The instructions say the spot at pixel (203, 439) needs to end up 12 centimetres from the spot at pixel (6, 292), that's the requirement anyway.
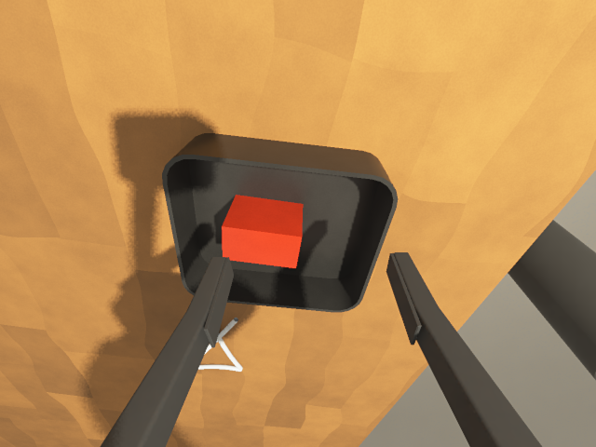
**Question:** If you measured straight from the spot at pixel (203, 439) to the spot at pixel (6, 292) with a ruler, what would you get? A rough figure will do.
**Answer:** 37 centimetres

